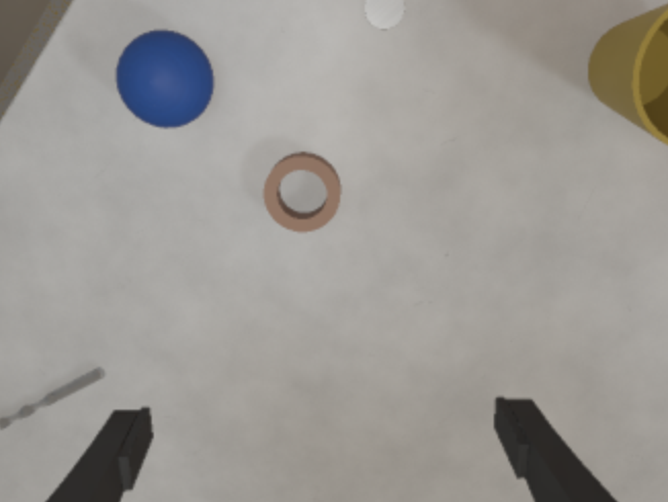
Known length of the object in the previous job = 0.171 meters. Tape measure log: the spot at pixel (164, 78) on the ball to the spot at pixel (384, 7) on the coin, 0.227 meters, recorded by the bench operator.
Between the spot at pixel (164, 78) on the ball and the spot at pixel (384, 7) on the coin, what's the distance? 0.227 meters
